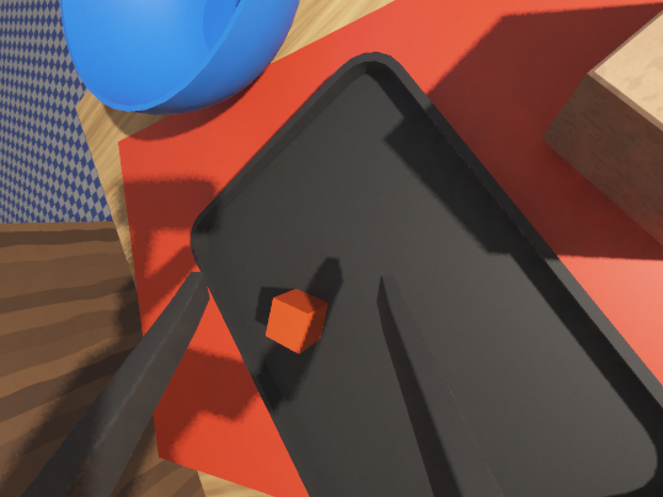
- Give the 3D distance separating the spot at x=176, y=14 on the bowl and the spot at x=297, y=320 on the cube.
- Estimated: 241 millimeters.
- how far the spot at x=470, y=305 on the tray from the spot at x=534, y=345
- 30 millimeters or so.
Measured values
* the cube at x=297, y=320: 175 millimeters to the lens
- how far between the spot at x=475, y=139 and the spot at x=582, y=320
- It comes to 93 millimeters.
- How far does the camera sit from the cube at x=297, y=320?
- Depth: 175 millimeters.
